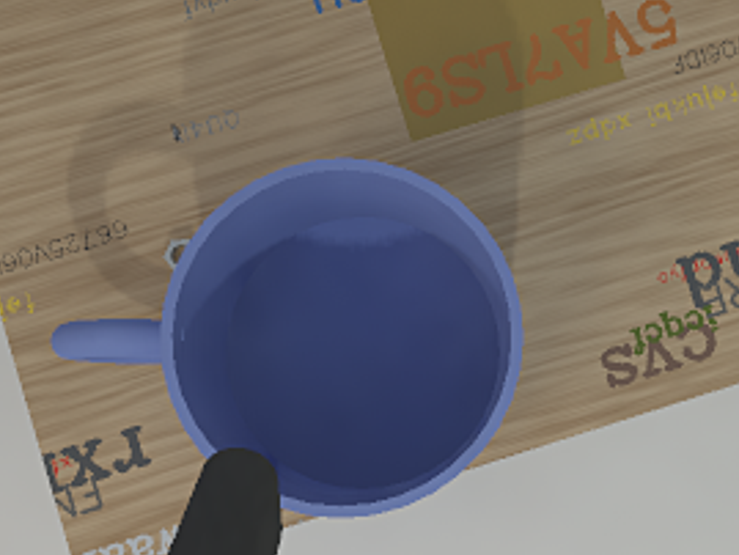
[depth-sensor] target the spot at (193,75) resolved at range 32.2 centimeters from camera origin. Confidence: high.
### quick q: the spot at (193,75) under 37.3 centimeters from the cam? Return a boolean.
True

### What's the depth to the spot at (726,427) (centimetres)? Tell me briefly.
Depth: 30.6 centimeters.

